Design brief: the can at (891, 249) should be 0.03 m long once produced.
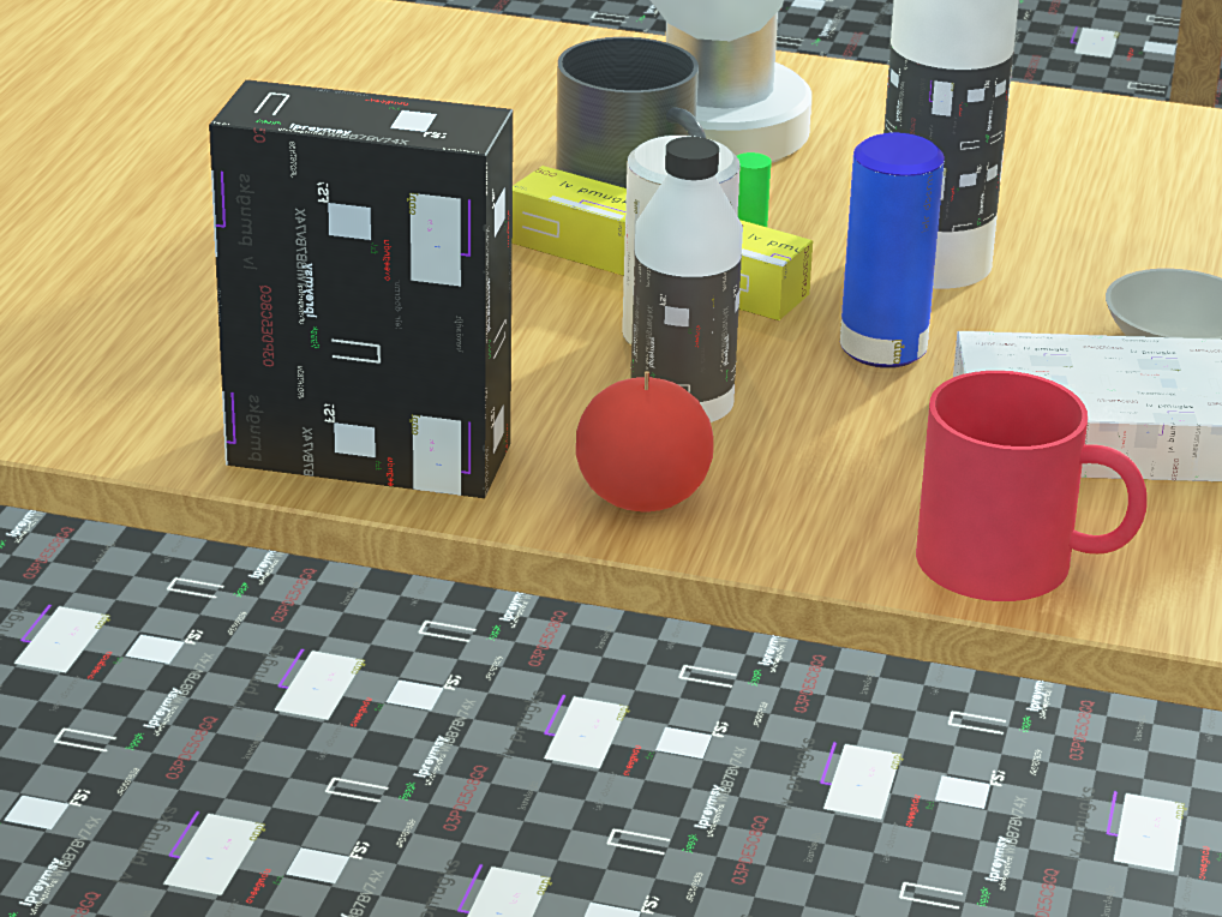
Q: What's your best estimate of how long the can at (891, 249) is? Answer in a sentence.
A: It's 0.14 m long.
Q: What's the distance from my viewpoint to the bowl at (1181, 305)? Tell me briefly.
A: Approximately 1.78 m.
